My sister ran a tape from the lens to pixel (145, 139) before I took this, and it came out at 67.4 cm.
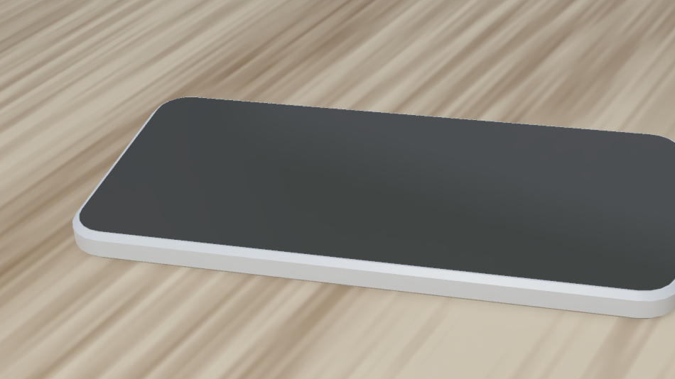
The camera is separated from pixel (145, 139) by 67.4 cm.
